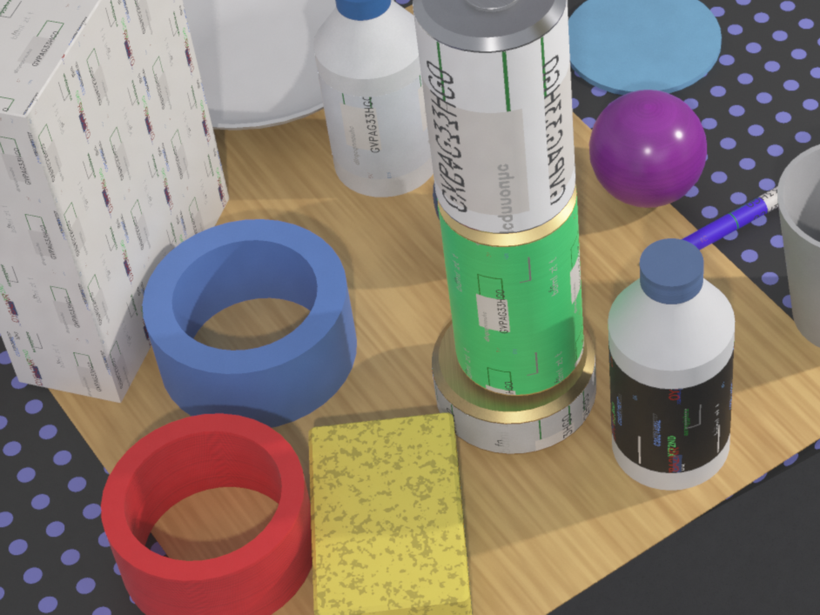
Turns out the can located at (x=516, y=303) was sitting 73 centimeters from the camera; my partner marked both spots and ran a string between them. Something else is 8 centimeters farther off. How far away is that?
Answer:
That comes to 81 centimeters.
